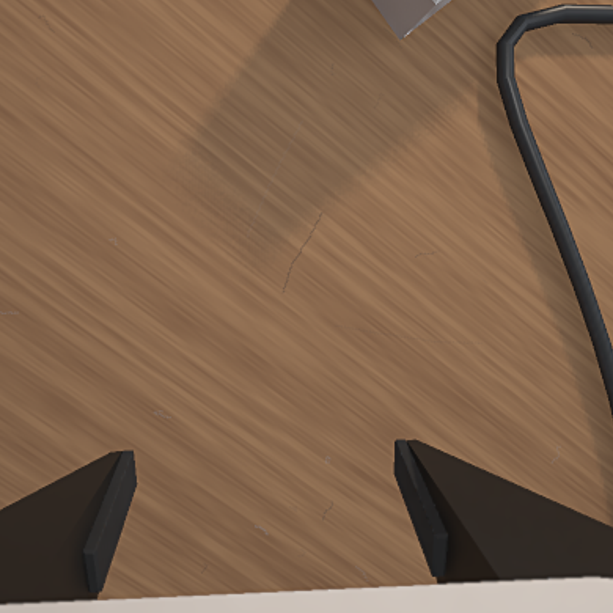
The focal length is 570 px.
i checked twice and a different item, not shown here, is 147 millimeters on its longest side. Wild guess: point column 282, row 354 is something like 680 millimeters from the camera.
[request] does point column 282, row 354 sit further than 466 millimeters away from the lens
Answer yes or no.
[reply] No
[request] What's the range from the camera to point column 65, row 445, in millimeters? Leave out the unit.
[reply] 202
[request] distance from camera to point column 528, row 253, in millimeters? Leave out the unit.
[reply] 225
